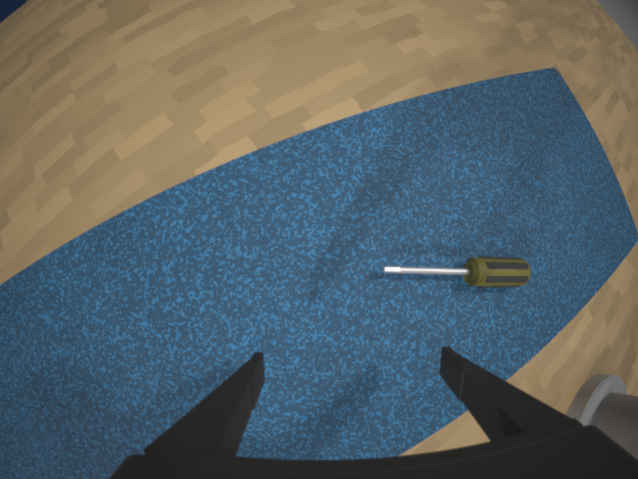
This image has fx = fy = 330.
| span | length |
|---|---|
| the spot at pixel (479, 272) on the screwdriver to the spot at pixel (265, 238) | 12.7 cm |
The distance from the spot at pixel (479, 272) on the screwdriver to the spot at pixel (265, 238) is 12.7 cm.
